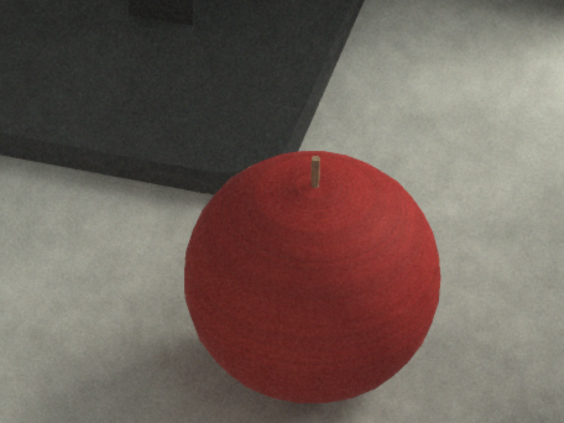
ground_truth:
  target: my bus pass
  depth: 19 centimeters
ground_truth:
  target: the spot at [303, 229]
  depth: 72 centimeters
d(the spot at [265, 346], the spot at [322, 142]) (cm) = 18
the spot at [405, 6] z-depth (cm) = 96
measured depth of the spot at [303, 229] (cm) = 72
